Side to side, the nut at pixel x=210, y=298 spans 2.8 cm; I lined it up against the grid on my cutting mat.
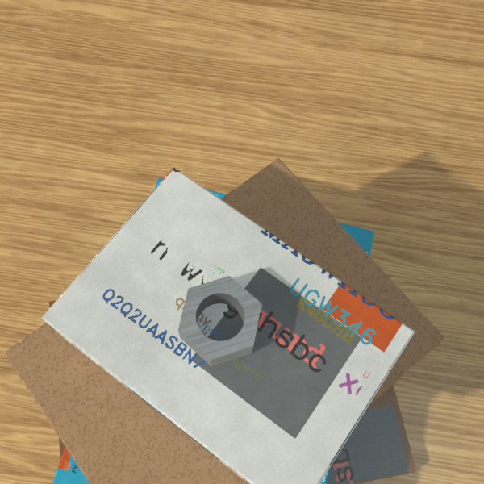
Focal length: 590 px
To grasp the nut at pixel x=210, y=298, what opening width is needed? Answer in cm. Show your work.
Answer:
Real size = 2.8 cm (as stated)
So the width is 2.8 cm.
